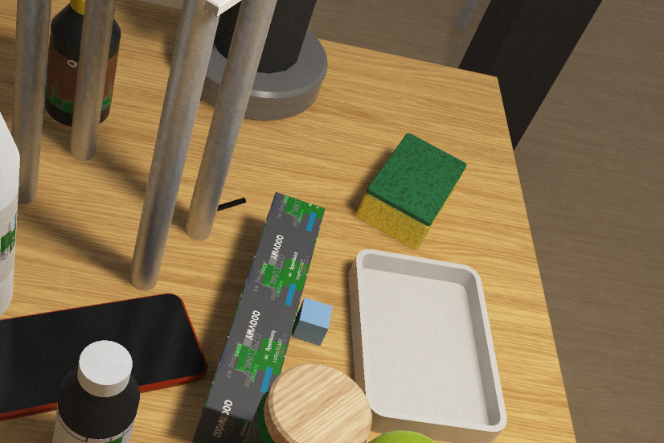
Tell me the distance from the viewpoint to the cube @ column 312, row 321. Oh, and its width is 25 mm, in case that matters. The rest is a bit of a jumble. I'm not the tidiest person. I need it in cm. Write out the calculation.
Actual size: about 2.5 cm (as stated)
Endpoints: (297, 317), (328, 326)
Apparent size = sqrt((328 - 297)^2 + (326 - 317)^2) = 32 px
Focal length: about 930 px
Distance = focal length * actual size / apparent size = 930 * 2.5 / 32 = 72.7 cm
